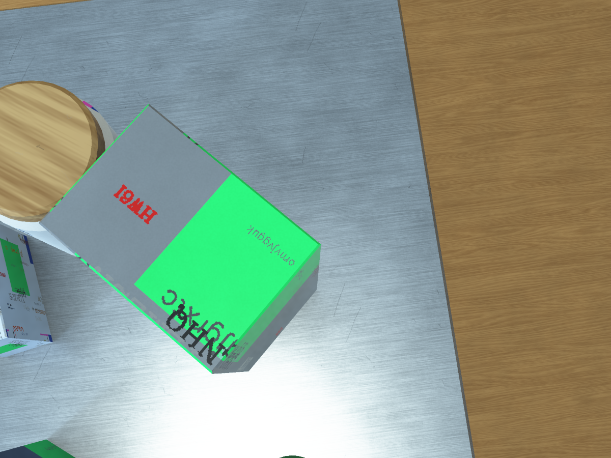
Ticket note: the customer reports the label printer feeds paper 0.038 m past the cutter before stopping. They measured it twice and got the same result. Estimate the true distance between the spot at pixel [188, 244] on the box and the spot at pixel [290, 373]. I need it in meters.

0.169

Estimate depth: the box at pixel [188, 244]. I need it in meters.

0.264

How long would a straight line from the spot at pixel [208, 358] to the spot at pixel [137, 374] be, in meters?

0.171

